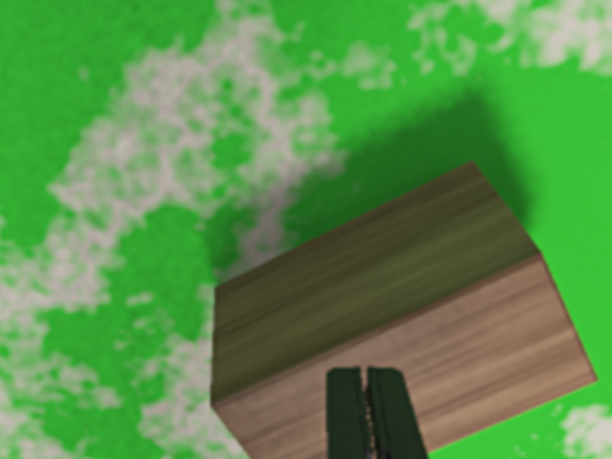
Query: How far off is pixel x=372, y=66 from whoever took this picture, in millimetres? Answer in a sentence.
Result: The distance between the lens and pixel x=372, y=66 is 181 mm.
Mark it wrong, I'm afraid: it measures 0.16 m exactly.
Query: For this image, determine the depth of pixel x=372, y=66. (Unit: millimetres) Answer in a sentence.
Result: In camera coordinates, pixel x=372, y=66 has a depth of 160 mm.
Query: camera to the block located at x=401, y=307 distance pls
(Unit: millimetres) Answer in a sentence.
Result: The z-distance from the camera to the block located at x=401, y=307 is 143 mm.
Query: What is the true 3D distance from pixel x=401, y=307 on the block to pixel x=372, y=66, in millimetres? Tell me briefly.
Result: Straight-line distance, pixel x=401, y=307 on the block to pixel x=372, y=66: 54 mm.
